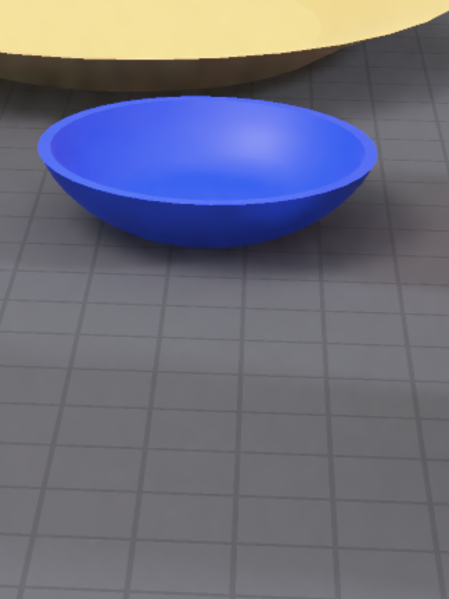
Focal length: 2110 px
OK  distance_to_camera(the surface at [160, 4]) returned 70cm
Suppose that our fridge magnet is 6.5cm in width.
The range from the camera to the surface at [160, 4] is 70cm.
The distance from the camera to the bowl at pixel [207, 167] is 54.5cm.
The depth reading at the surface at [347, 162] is 52.4cm.
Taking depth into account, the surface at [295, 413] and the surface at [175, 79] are 20.8cm apart.
